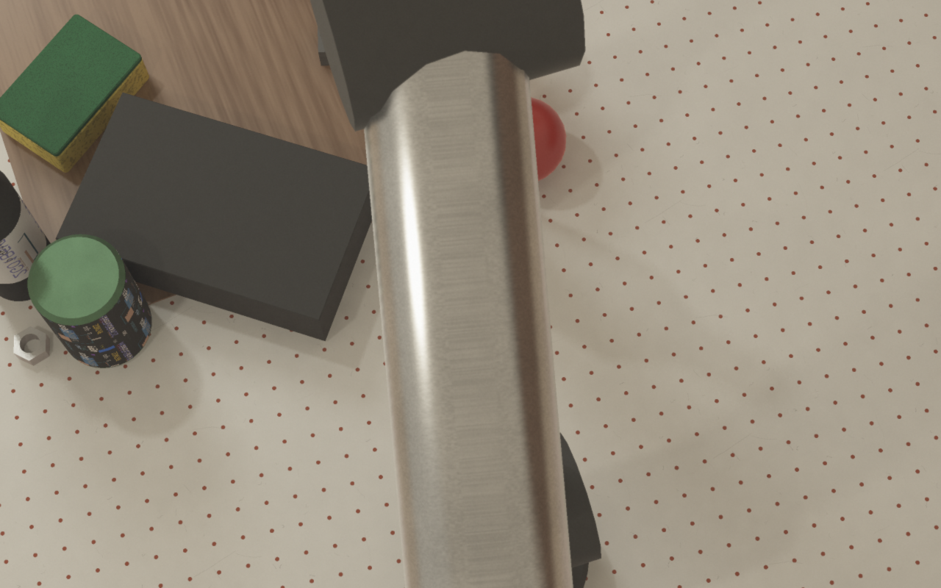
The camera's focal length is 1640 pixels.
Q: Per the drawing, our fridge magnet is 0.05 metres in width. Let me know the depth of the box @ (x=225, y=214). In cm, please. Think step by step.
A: Physical size ≈ 14.6 cm
Edges: (192, 298), (245, 129)
Size in the image = √((245 - 192)² + (298 - 129)²) = 177 px
Depth = focal length · physical size / size in the image = 1640 · 14.6 / 177 = 135.3 cm
